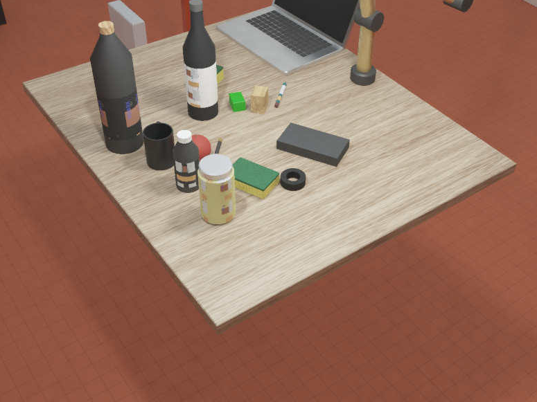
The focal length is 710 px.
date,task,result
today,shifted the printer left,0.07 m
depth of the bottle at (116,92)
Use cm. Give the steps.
Physical size ≈ 8.6 cm
Opposite edges: (95, 91), (135, 83)
Size in the image = √((135 − 95)² + (91 − 83)²) = 41 px
Depth = focal length × physical size ÷ size in the image = 710 × 8.6 ÷ 41 = 148.9 cm
